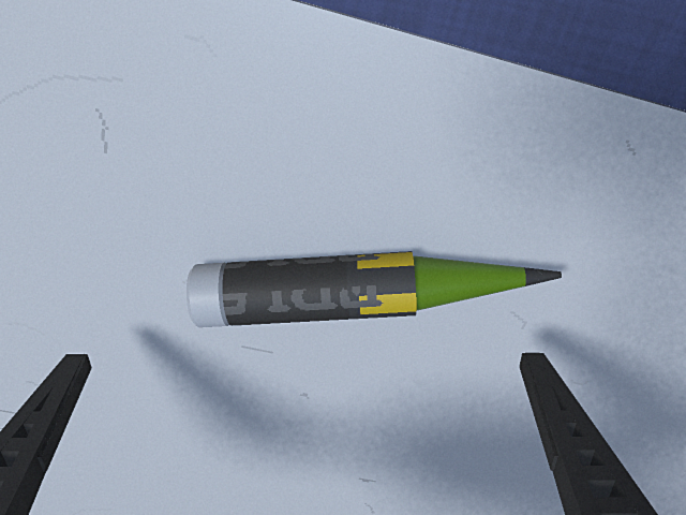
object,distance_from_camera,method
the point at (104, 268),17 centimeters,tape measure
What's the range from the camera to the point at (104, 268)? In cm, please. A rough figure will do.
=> 17 centimeters.
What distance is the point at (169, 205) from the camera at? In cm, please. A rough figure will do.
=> 16 centimeters.
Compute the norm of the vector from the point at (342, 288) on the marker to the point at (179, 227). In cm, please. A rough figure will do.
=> 4 centimeters.
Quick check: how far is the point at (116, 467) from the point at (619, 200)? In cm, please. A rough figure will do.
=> 18 centimeters.
